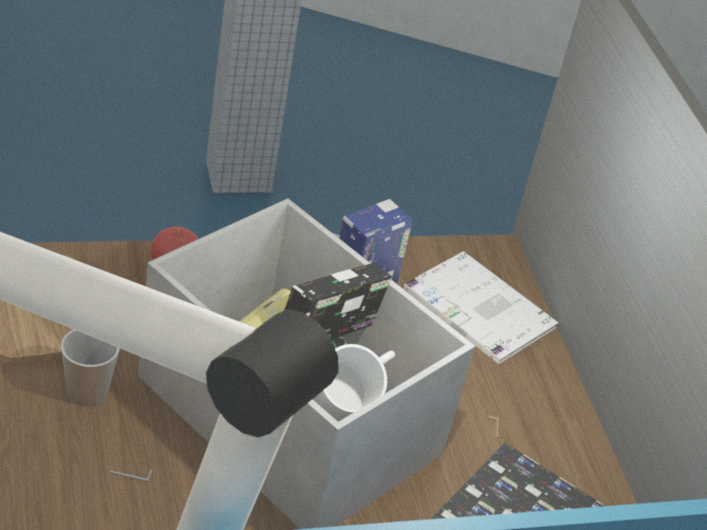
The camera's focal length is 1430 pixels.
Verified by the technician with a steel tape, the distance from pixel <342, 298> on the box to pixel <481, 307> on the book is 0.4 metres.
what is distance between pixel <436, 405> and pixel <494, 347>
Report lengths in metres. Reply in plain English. 0.28 metres
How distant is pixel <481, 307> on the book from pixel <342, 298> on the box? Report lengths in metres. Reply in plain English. Straight line: 0.4 metres.
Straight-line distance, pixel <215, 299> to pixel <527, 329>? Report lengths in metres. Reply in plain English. It comes to 0.45 metres.
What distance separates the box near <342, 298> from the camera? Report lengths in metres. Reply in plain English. That's 1.69 metres.
